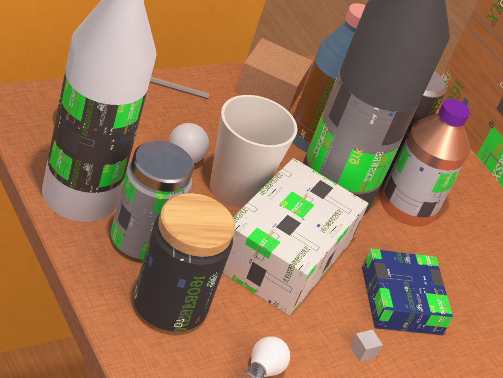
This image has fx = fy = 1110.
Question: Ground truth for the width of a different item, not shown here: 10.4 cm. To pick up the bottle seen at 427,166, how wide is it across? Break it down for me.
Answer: Distance ≈ 118.5 cm
Opposite edges: (402, 147), (457, 175)
Size in pixels = √((457 − 402)² + (175 − 147)²) = 62 px
Real size = distance × size in pixels / focal length = 118.5 × 62 / 1110 = 6.6 cm
